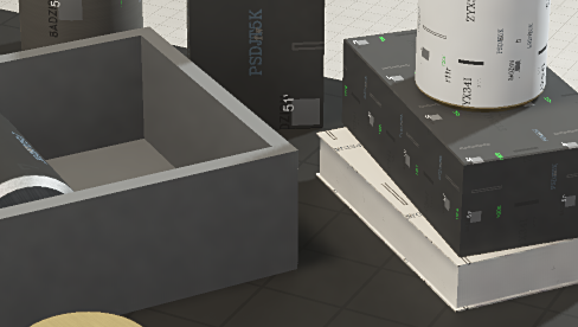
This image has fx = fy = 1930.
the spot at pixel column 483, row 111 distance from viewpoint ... 1082 millimeters
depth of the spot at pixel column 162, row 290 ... 1060 millimeters
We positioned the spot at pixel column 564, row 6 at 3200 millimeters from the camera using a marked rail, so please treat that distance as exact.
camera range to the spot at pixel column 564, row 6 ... 3200 millimeters
